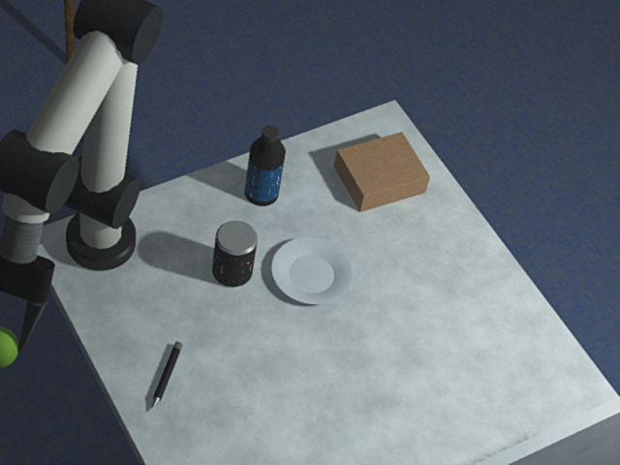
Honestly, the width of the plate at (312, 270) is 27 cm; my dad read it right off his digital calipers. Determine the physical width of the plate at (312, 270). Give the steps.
True size = 27.0 cm (as stated)
Answer: 27.0 cm
